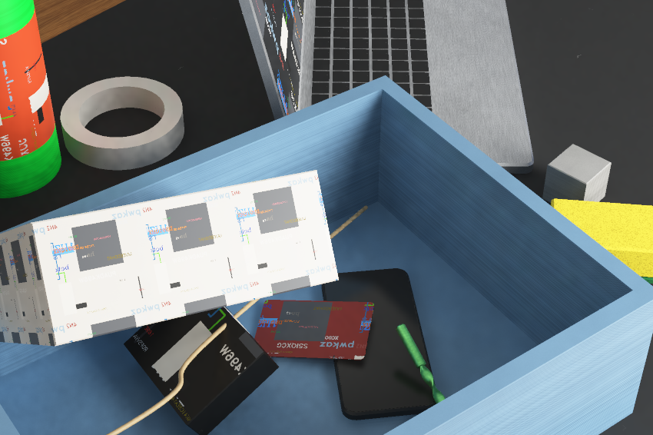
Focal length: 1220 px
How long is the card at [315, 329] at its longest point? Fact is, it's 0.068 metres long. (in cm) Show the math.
True span ~ 6.8 cm, as given
Answer: 6.8 cm
